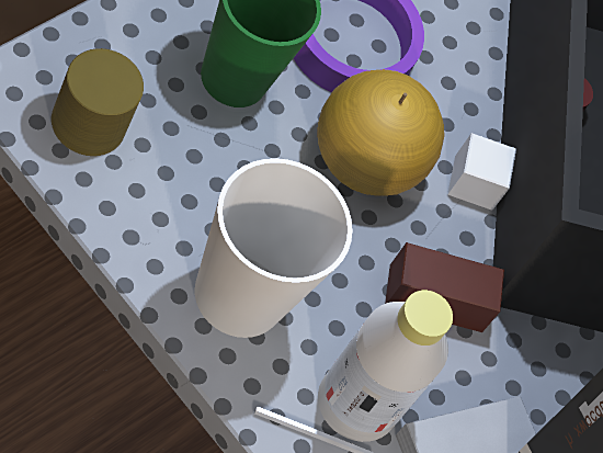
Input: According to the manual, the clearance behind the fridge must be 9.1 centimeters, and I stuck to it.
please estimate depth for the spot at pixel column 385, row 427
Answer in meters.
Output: 1.29 m.
